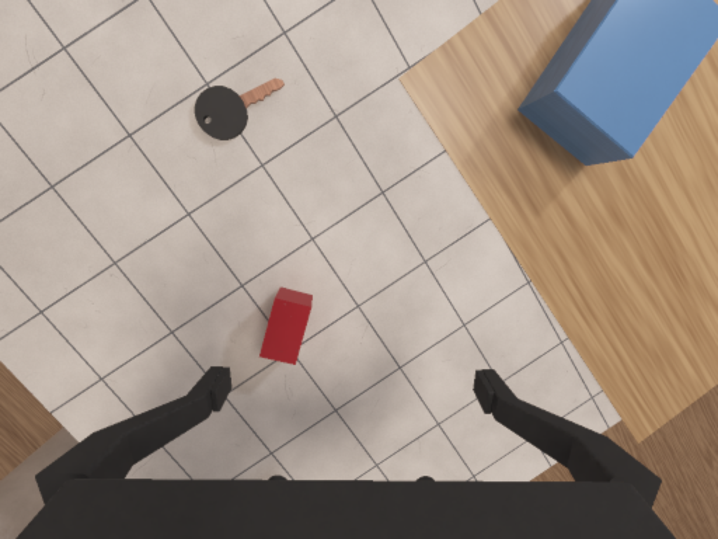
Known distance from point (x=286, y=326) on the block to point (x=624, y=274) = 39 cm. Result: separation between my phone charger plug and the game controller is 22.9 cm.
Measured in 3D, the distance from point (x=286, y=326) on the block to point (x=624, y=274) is 39 cm.
